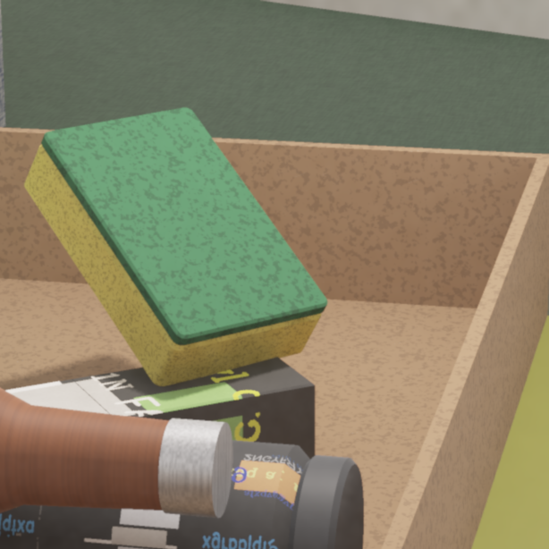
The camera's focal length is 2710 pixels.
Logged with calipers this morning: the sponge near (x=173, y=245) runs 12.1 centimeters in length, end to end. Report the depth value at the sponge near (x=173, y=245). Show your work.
Real size ≈ 12.1 cm (from the question)
Opposite edges: (96, 122), (254, 362)
Apparent size = √((254 − 96)² + (362 − 122)²) = 287 px
Distance = focal length × real size / apparent size = 2710 × 12.1 / 287 = 114.3 cm
